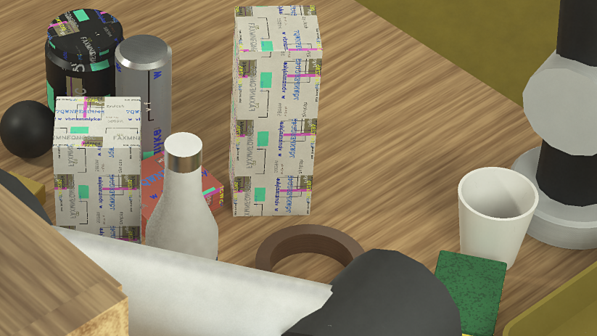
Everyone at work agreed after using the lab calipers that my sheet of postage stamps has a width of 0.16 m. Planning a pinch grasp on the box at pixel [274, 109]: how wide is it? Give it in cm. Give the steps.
Distance ≈ 158.9 cm
Edge pixels: (231, 109), (317, 112)
Size in pixels = √((317 - 231)² + (112 - 109)²) = 86 px
Focal length ≈ 1760 px
Actual size = distance × size in pixels / focal length = 158.9 × 86 / 1760 = 7.8 cm
